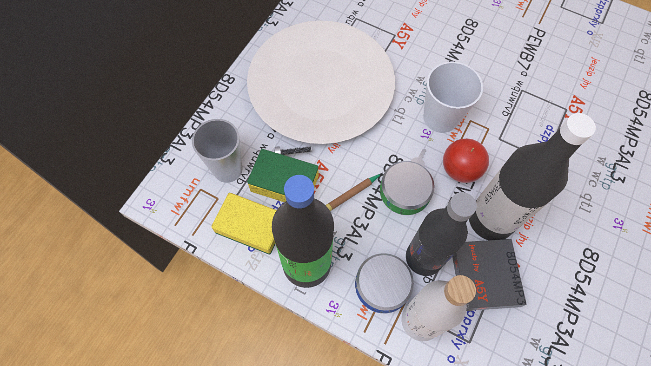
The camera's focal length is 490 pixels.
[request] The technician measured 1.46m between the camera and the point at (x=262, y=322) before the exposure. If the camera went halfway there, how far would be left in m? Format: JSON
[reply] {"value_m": 0.73}
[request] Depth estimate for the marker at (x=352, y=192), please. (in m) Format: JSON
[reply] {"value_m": 0.81}
